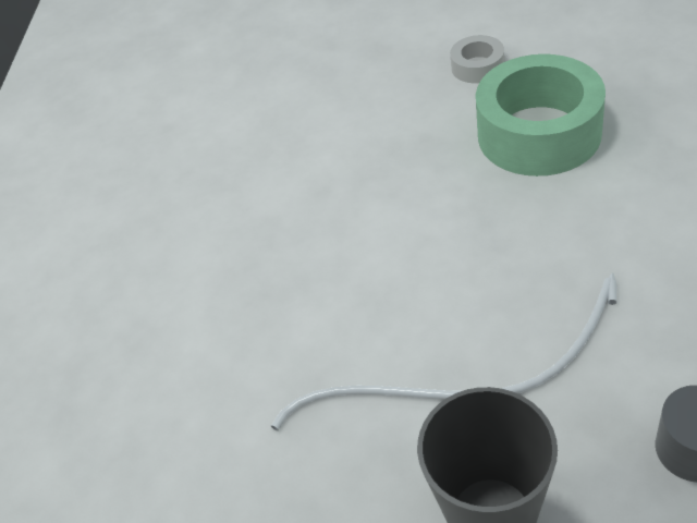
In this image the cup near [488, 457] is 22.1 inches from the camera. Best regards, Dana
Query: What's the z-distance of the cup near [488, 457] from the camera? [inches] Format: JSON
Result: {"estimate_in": 22.1}
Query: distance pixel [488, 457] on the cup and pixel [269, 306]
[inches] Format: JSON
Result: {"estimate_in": 9.3}
